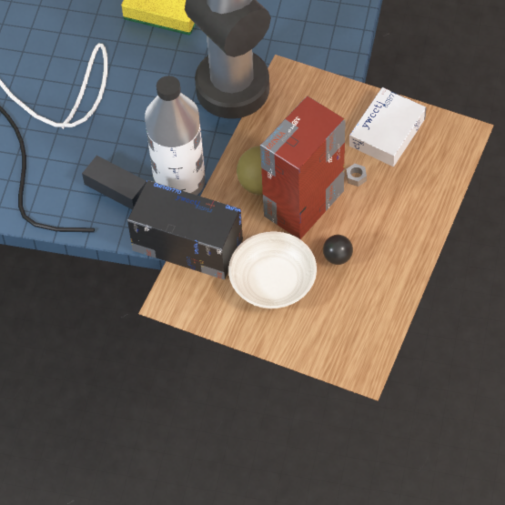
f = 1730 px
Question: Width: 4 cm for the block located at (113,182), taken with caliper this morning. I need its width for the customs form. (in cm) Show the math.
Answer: True size ≈ 4.0 cm, as given
There's nothing to calculate: the width is 4.0 cm.
